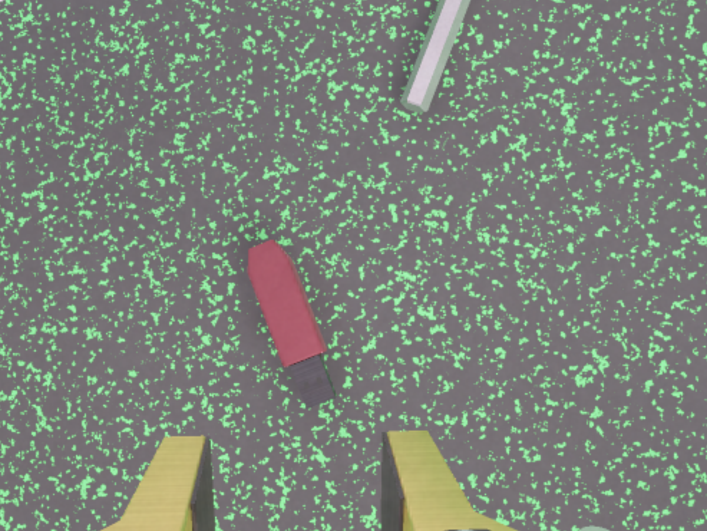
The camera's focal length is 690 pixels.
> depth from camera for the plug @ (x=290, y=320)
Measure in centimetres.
17.6 cm
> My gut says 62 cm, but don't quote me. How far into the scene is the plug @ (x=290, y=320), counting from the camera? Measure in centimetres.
17.6 cm
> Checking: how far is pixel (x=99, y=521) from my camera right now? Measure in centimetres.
18.5 cm
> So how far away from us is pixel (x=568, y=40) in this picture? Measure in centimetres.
18.9 cm
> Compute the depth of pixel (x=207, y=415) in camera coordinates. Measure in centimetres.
18.6 cm
